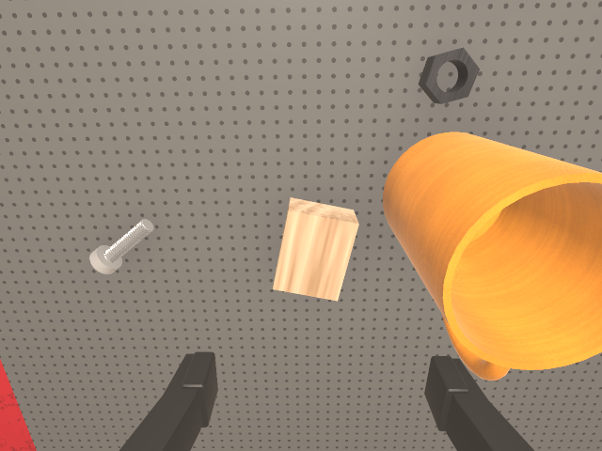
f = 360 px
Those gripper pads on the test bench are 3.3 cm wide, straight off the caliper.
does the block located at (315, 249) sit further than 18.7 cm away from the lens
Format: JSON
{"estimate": true}
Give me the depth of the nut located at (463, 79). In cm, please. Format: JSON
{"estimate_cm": 20.2}
